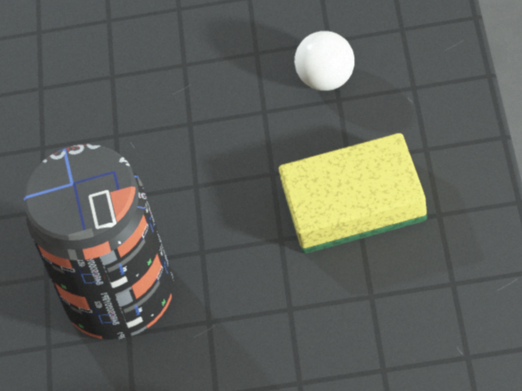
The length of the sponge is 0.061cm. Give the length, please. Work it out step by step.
0.061cm can't be right, so I'll go by the picture.
Depth ≈ 112.5 cm
Endpoints: (290, 210), (416, 175)
Span in the image = √((416 − 290)² + (210 − 175)²) = 131 px
Focal length ≈ 1710 px
Real span = depth × span in the image ÷ focal length = 112.5 × 131 ÷ 1710 = 8.6 cm
